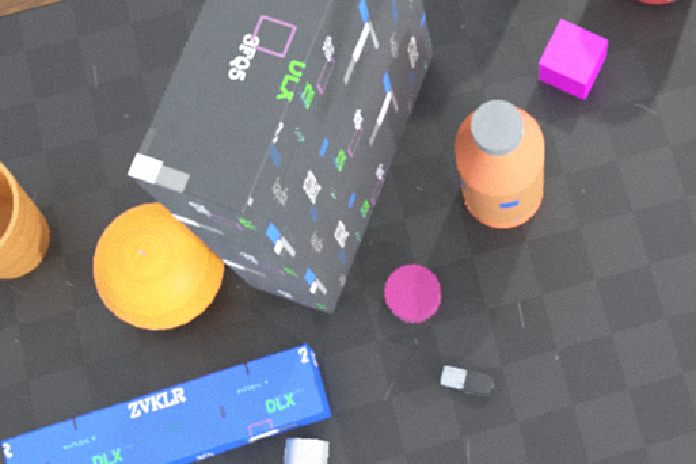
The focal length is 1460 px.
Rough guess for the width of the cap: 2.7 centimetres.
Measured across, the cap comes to 3.4 centimetres.
